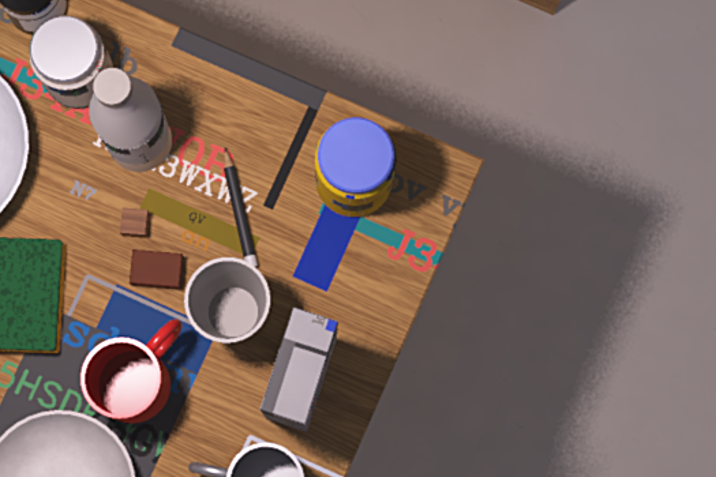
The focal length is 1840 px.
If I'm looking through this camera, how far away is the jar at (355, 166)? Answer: approximately 1.58 metres
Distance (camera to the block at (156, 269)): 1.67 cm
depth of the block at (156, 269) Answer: I think there's been a mix-up: it looks like 1.67 metres, not 1.67 cm.
